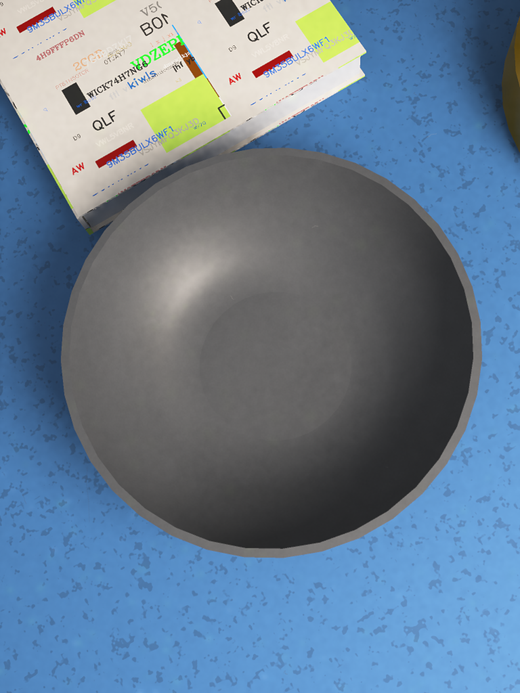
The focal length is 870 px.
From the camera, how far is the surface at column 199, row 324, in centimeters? 35.1 cm.
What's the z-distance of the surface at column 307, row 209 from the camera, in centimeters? 34 cm.
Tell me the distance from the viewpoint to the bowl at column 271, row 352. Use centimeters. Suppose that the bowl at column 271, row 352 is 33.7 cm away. 33.7 cm.
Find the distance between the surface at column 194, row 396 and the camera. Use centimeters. 33.5 cm.
